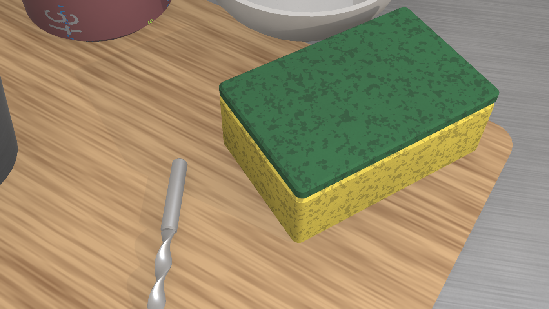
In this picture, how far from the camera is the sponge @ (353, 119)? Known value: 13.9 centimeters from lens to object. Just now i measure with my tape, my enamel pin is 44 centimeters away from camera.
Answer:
The camera is 13.9 centimeters from the sponge @ (353, 119).
